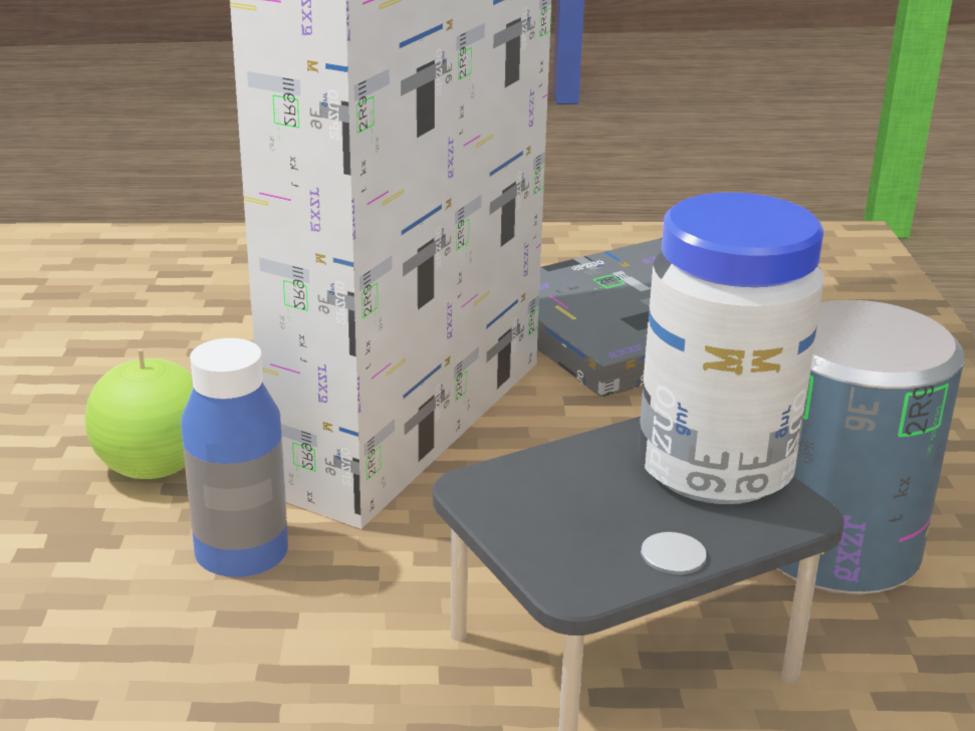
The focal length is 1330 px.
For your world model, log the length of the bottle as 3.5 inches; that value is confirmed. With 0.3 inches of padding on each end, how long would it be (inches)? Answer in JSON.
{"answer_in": 4.1}
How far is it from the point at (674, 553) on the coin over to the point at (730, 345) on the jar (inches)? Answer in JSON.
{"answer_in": 2.5}
